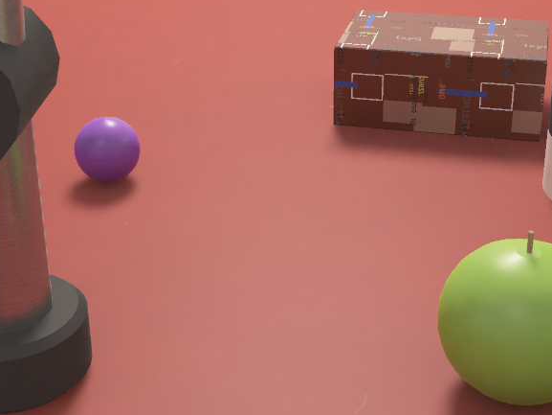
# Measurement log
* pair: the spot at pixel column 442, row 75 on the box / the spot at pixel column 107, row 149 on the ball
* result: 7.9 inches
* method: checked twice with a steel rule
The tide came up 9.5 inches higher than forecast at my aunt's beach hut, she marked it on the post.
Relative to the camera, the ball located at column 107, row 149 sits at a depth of 22.1 inches.
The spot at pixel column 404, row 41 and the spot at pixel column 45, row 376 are 12.9 inches apart.
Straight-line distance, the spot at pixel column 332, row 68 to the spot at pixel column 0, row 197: 15.8 inches.
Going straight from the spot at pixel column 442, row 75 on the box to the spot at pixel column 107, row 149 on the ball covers 7.9 inches.
